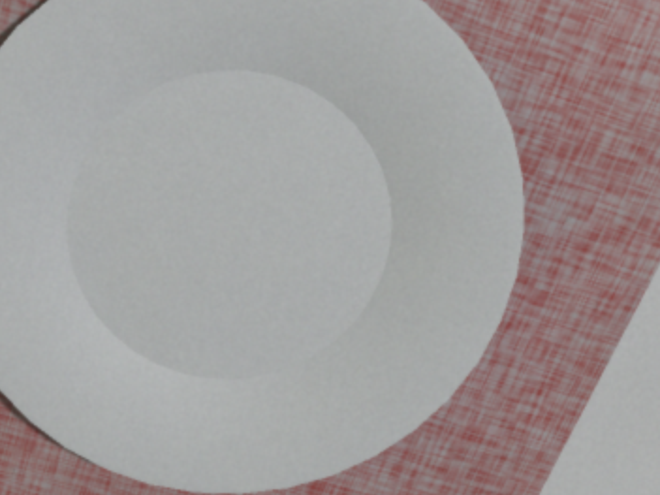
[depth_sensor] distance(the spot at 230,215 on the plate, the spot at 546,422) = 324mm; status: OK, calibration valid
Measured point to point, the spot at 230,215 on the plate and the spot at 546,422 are 324mm apart.
